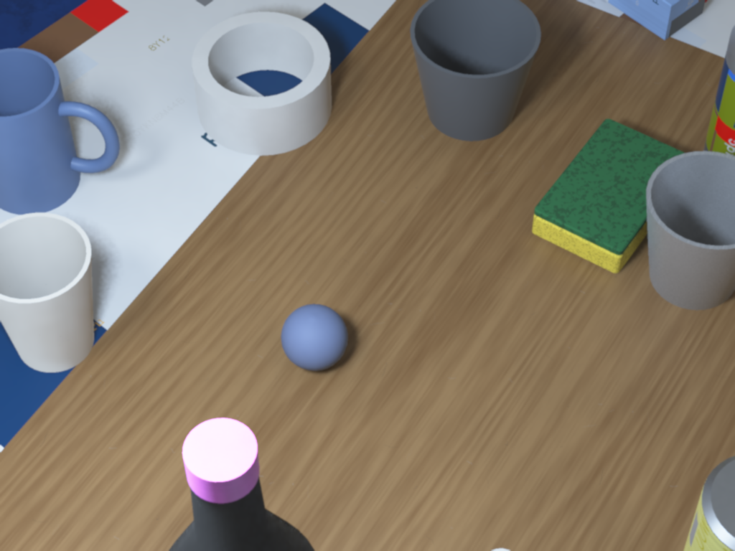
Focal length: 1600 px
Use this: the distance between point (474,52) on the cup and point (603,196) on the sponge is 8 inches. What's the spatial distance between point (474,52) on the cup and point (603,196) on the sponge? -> 8 inches
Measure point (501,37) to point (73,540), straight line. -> 23.3 inches
